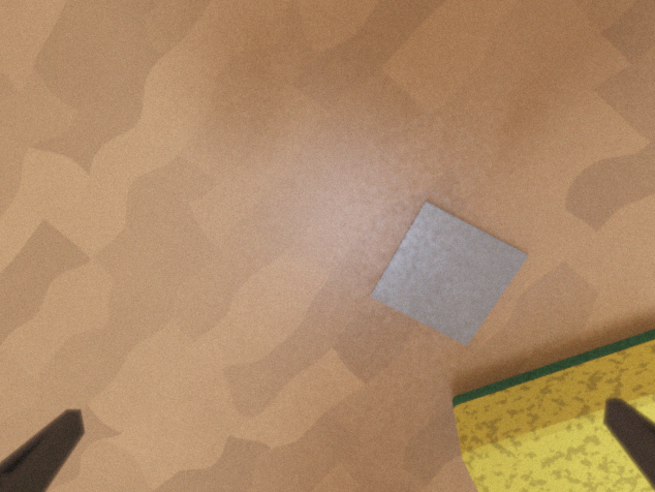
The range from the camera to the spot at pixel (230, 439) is 26 cm.
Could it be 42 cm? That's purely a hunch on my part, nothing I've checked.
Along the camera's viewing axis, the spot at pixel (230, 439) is 26 cm out.
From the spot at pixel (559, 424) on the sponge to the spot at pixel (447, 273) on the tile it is 6.9 cm.
